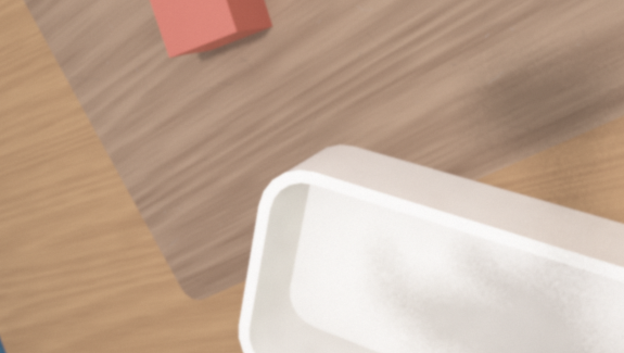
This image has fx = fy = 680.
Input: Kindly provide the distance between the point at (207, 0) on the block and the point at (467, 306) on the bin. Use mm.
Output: 233mm
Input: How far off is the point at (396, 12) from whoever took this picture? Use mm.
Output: 384mm
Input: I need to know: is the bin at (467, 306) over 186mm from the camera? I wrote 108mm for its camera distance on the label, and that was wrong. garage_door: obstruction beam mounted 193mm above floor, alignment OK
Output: yes
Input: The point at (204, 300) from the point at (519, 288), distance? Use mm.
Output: 218mm
